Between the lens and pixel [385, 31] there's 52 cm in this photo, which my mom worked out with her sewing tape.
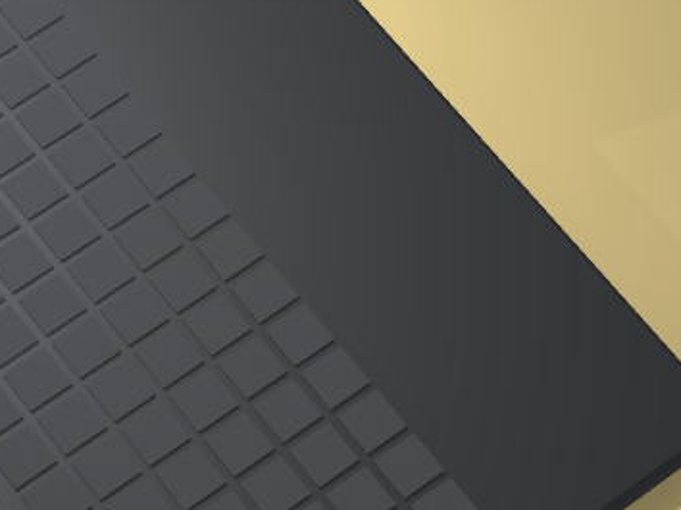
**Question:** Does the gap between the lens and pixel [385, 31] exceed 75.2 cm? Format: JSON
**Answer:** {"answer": false}

